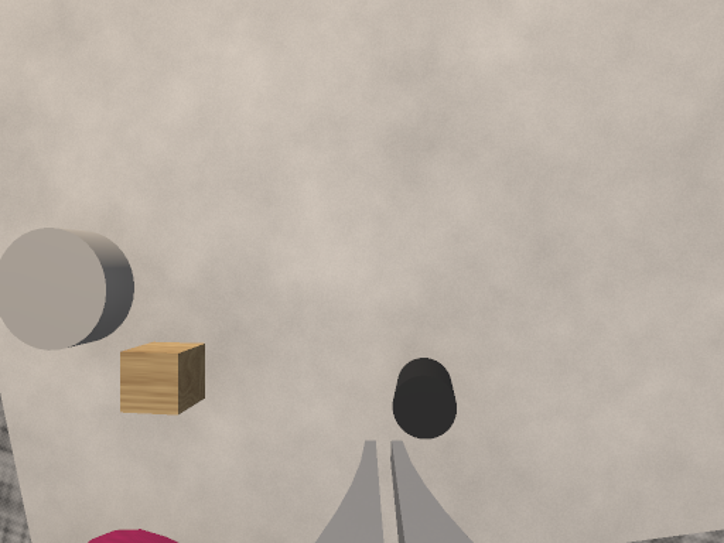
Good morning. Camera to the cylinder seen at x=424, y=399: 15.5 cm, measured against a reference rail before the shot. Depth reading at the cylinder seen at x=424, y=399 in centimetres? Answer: 15.5 cm
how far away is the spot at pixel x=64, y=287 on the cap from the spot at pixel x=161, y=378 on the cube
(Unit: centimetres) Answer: About 5.1 cm
